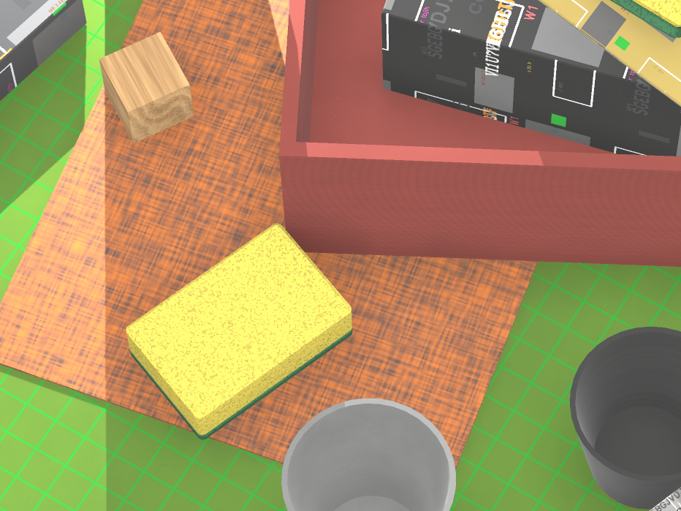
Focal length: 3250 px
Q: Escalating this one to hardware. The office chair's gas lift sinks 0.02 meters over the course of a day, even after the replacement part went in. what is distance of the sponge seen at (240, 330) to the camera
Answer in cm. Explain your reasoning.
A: Actual size ~ 11.0 cm
Endpoints: (158, 388), (321, 272)
Size in pixels = sqrt((321 - 158)**2 + (388 - 272)**2) = 200 px
Depth = focal length * actual size / size in pixels = 3250 * 11.0 / 200 = 178.8 cm
